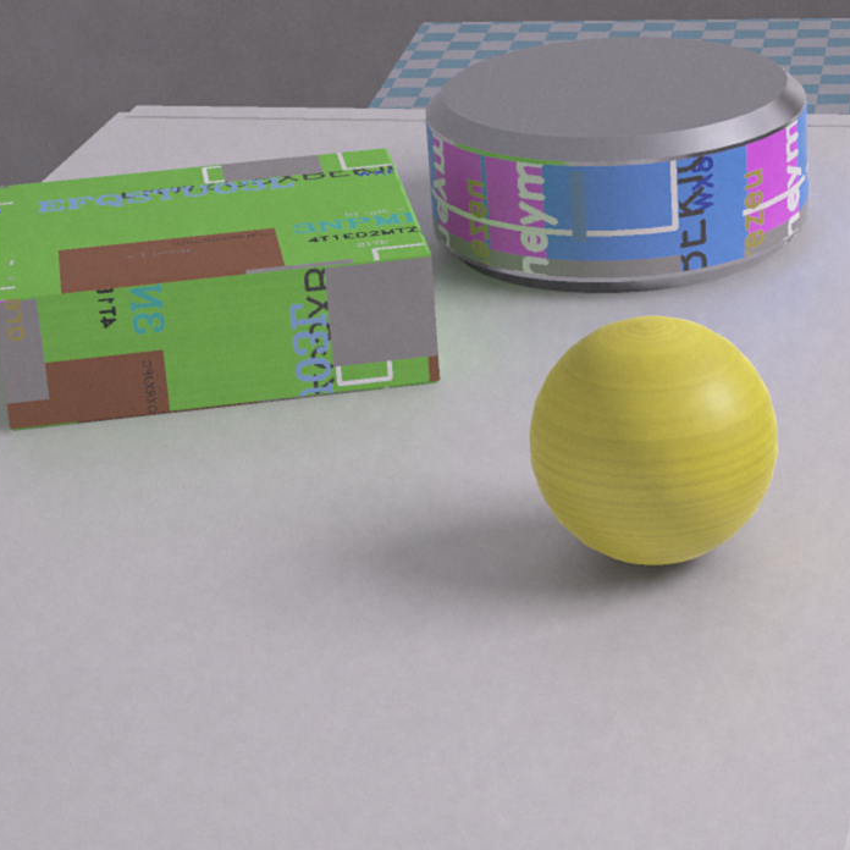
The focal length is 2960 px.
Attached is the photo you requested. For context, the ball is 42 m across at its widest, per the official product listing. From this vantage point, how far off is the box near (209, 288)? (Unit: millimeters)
576 mm or so.
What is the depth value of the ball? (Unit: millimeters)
Somewhere near 488 mm.
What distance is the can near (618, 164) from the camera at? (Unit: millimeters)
I'd say 621 mm.
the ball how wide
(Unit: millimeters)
I think there's been a mix-up: it looks like 42 mm, not 42 m.
